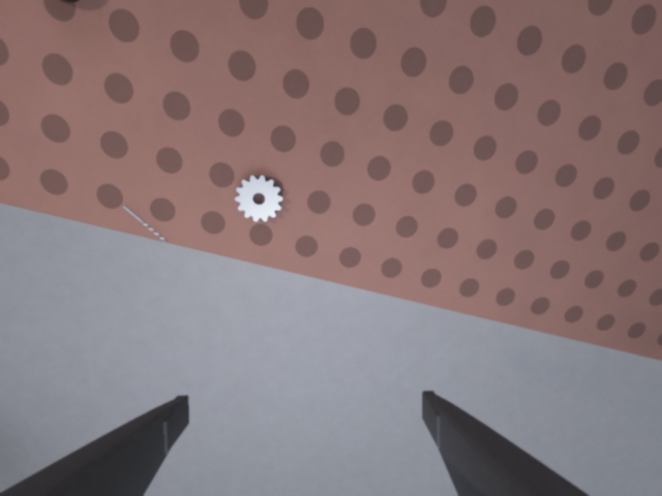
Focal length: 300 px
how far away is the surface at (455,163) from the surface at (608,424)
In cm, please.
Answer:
~235.9 cm.
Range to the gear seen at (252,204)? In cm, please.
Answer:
~33 cm.
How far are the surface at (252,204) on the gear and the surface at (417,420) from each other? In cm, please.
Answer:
~173.9 cm.
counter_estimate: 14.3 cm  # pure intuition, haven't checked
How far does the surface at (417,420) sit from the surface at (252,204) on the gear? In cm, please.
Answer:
~173.9 cm.
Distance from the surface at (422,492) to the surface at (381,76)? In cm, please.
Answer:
~230.8 cm.
